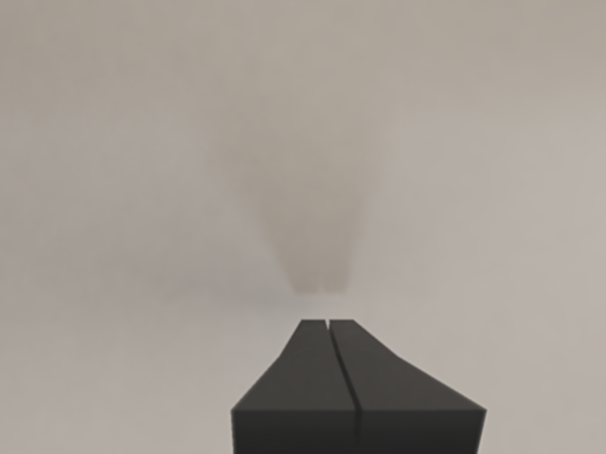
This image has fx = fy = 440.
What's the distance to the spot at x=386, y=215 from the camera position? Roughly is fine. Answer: The spot at x=386, y=215 sits about 11 cm away.
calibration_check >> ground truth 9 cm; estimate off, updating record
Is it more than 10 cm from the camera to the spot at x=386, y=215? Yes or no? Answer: No.
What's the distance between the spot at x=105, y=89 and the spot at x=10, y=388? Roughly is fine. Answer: 7 cm
